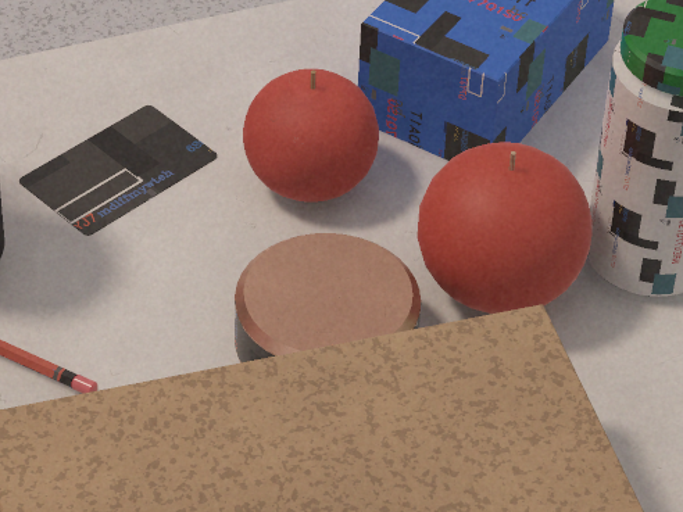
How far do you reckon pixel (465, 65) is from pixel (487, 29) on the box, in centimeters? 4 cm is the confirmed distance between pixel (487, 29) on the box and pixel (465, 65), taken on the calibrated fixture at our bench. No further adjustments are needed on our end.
4 centimetres
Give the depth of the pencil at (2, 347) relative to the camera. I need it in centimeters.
134.9 centimetres
